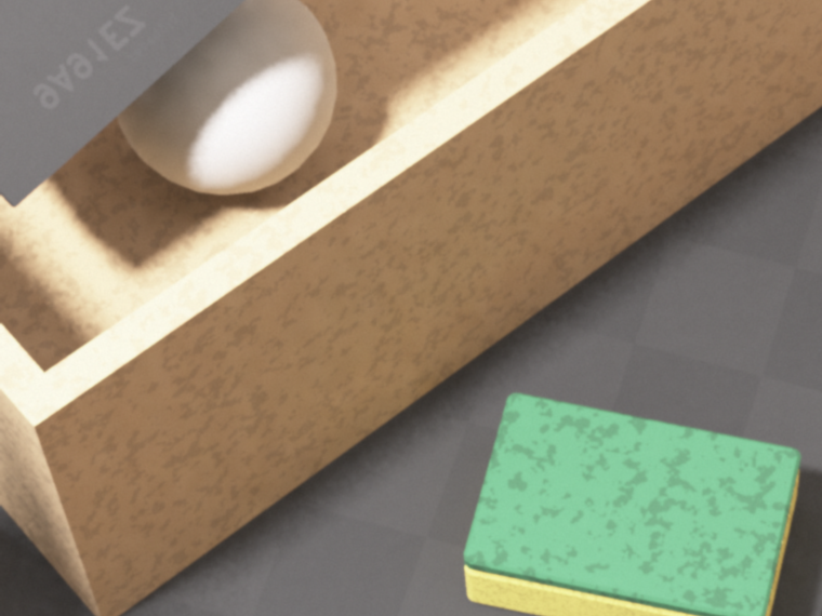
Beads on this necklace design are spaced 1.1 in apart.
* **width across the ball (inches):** 2.5
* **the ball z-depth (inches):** 34.9
